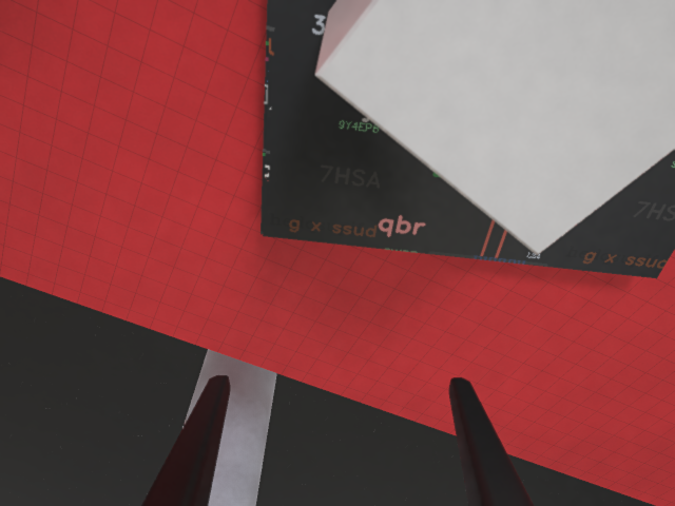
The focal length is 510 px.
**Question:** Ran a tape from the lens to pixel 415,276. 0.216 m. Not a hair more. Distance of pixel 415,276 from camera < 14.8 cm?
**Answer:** No

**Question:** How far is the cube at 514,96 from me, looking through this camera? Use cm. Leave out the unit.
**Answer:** 9.6

